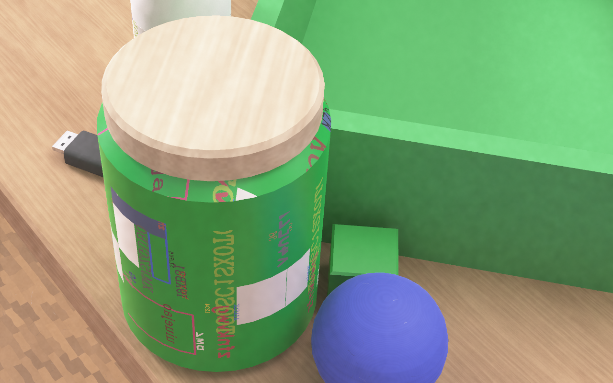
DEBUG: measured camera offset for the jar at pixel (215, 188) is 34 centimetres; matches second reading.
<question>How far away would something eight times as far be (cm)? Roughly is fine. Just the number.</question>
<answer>272</answer>
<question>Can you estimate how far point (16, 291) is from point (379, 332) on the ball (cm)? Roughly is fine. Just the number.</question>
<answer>97</answer>
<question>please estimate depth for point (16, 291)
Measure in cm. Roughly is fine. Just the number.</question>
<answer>125</answer>
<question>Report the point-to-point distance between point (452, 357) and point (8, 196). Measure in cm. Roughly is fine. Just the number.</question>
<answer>23</answer>
